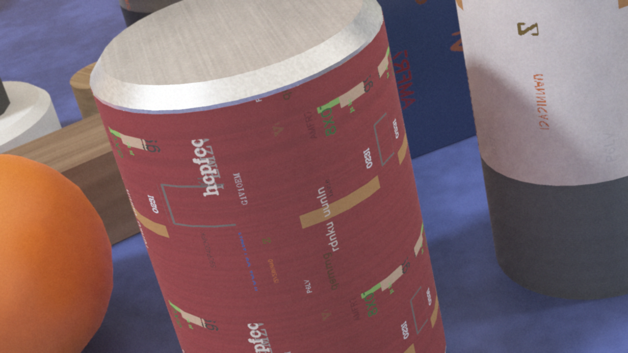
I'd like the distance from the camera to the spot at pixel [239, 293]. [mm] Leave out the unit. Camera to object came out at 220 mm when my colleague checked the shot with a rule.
220
